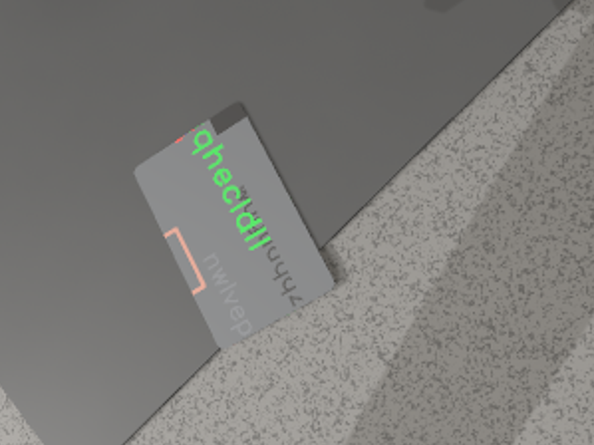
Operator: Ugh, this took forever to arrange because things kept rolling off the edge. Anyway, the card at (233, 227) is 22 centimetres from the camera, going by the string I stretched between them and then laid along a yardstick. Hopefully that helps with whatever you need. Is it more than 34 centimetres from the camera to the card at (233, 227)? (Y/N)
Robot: N
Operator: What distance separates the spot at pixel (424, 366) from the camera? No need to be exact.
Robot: 20 centimetres from the camera.
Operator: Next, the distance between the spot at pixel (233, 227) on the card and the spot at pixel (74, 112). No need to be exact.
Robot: It comes to 8 centimetres.
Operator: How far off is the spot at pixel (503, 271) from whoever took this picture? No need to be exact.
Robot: 20 centimetres.
